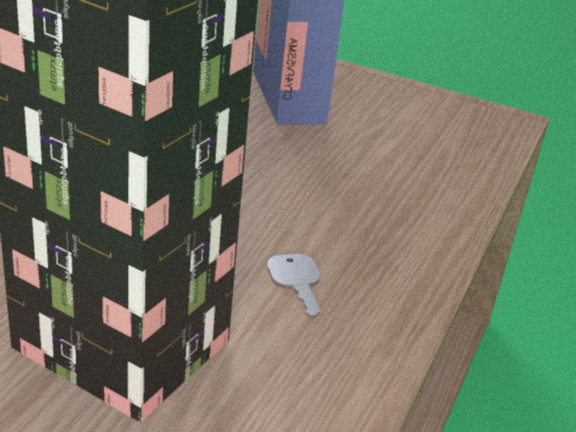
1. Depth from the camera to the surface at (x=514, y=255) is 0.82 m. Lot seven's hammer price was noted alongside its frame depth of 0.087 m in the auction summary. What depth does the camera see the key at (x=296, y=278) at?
approx. 0.441 m
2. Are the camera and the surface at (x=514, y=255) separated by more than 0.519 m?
yes
